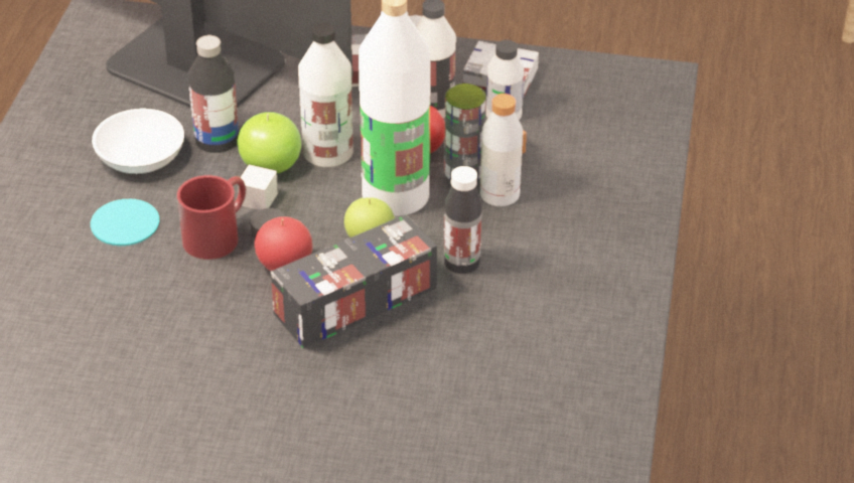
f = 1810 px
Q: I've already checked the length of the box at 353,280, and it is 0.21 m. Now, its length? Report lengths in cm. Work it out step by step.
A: Actual size ~ 21.0 cm, as given
There's nothing to calculate: the length is 21.0 cm.
